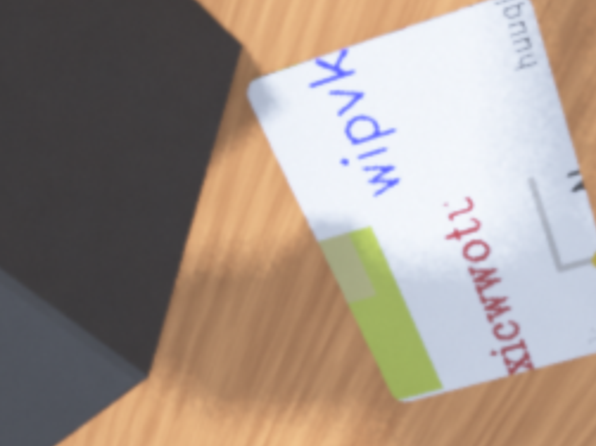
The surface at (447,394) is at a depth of 22cm.
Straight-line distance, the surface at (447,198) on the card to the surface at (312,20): 4cm.
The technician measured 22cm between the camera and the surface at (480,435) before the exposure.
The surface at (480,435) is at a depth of 22cm.
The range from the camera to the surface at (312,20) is 17cm.
